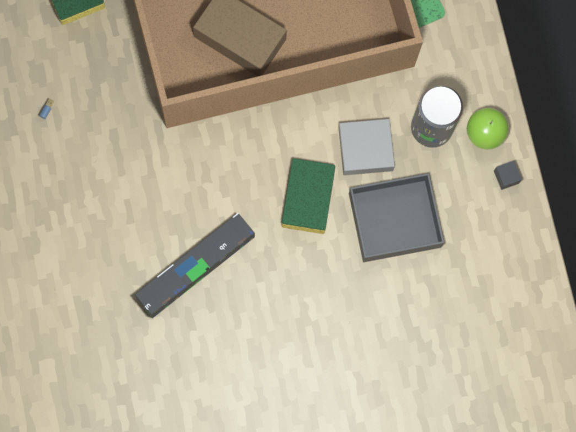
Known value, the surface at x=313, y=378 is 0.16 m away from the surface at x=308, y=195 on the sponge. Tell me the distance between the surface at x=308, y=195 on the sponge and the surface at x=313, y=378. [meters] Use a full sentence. In the real scene, the surface at x=308, y=195 on the sponge and the surface at x=313, y=378 are separated by 0.16 m, point to point.
